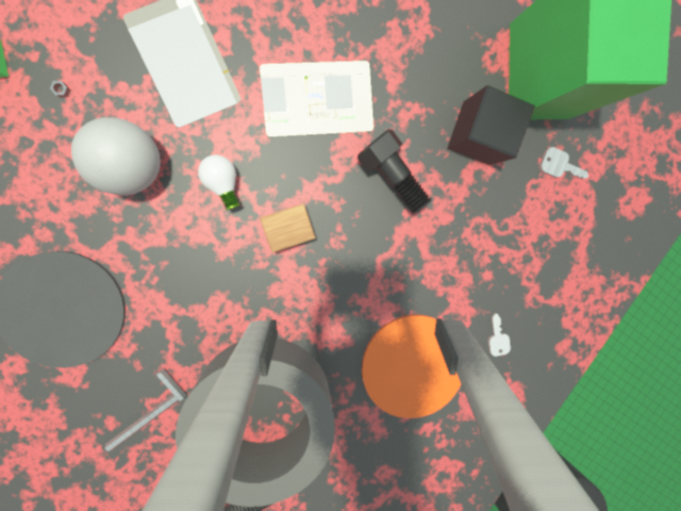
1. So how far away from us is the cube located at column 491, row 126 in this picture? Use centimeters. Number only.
26.1
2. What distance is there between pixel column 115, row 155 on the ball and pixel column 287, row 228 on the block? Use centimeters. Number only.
12
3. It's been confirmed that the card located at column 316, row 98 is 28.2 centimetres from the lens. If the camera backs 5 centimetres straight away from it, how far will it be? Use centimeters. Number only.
33.2
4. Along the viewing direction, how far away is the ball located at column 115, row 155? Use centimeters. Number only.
22.4
